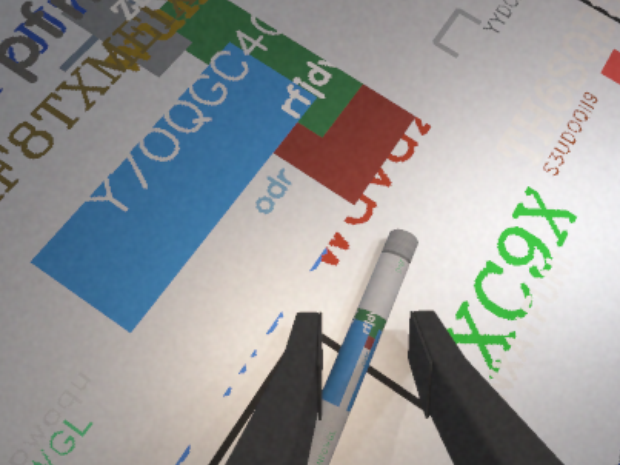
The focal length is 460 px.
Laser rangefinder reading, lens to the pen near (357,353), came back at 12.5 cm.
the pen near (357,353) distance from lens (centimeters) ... 12.5
